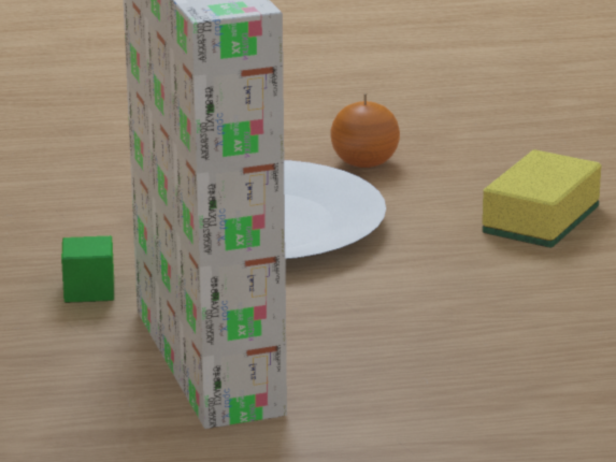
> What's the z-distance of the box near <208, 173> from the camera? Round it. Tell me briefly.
Looks like 1.4 meters.
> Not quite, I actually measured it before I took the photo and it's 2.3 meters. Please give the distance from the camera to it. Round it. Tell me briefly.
The camera is 2.3 meters from the box near <208, 173>.
